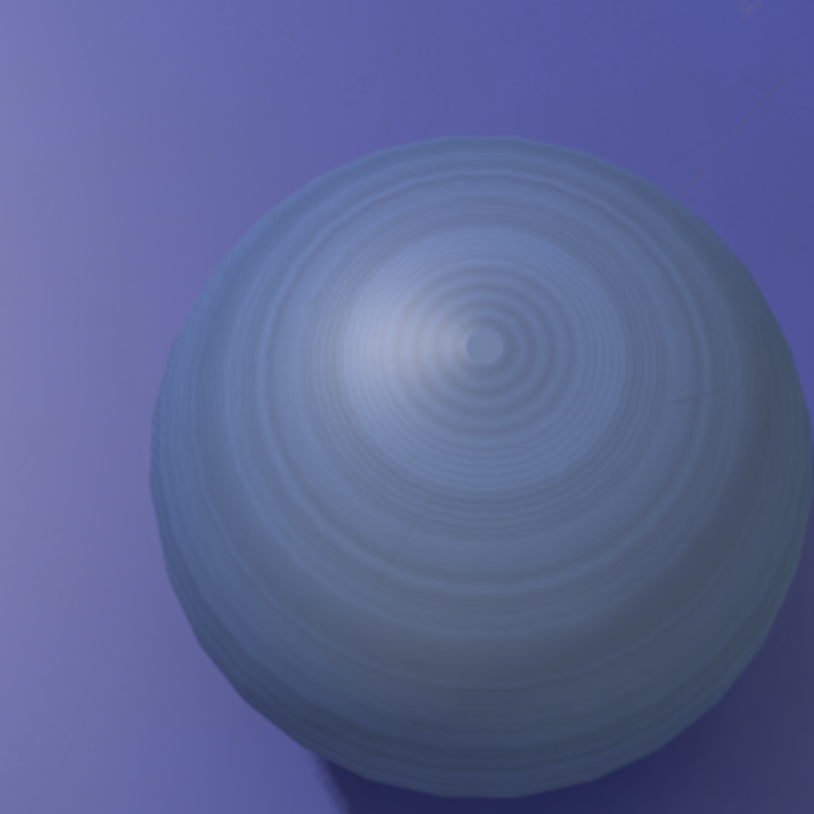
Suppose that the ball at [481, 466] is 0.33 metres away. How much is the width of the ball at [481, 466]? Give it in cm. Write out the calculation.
Depth ≈ 33.0 cm (from the question)
Edge pixels: (160, 535), (804, 397)
Apparent size = √((804 − 160)² + (535 − 397)²) = 659 px
Focal length ≈ 3490 px
Actual size = depth × apparent size / focal length = 33.0 × 659 / 3490 = 6.2 cm
